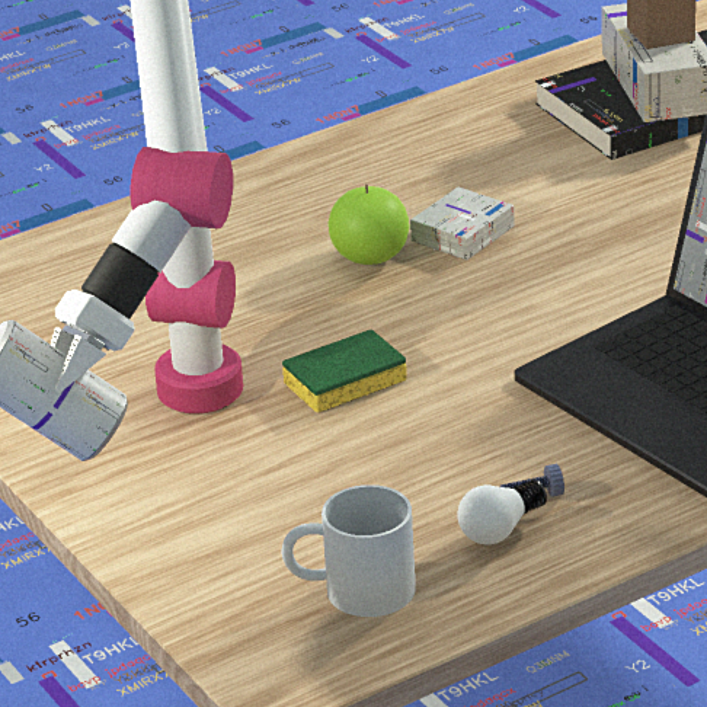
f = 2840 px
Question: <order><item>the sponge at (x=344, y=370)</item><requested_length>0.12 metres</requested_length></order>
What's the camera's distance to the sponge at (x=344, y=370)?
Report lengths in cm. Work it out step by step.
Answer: Real size ≈ 11.0 cm
Endpoints: (292, 389), (398, 351)
Size in the image = √((398 − 292)² + (389 − 351)²) = 113 px
Distance from the camera = focal length × real size ÷ size in the image = 2840 × 11.0 ÷ 113 = 276.5 cm
